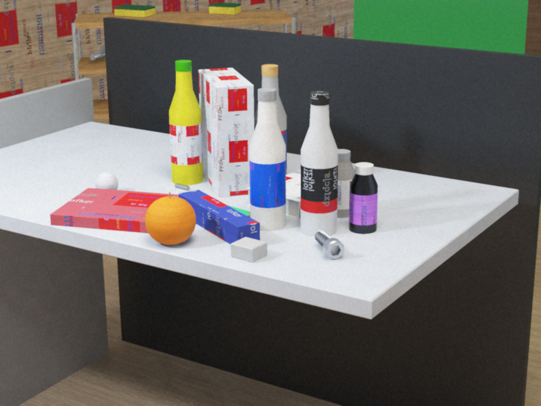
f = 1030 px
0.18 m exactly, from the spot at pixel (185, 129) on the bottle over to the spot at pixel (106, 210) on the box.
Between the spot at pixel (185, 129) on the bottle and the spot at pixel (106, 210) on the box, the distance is 0.18 m.
